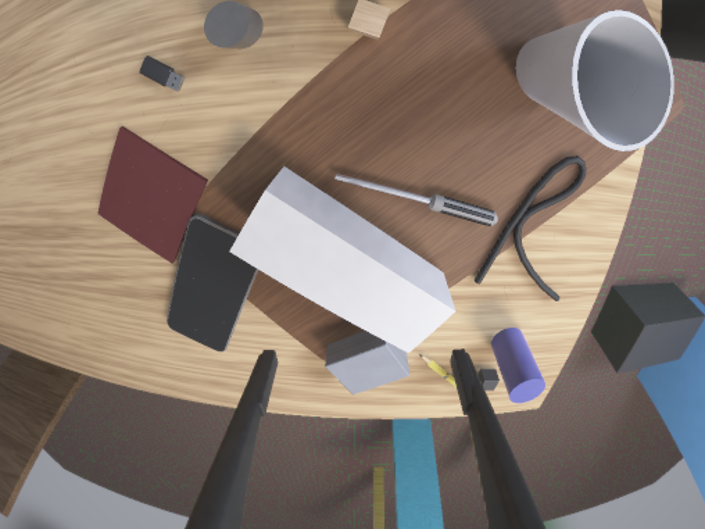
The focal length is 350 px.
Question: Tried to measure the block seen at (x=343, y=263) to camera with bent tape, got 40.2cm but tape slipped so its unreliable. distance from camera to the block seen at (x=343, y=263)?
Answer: roughly 22.8cm

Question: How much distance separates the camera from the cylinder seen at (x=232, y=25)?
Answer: roughly 16.8cm

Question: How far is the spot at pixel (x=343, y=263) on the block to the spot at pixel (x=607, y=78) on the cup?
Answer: roughly 21.9cm

